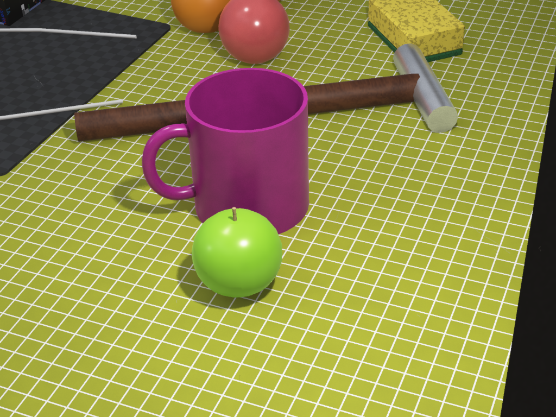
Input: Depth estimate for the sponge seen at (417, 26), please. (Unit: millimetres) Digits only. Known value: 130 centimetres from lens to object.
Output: 1300
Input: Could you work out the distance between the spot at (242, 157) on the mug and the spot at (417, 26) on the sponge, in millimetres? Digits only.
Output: 426
